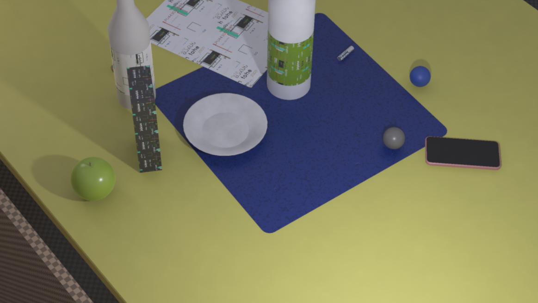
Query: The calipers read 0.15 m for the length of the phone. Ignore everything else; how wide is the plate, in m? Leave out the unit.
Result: 0.17
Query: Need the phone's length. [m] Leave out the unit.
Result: 0.15
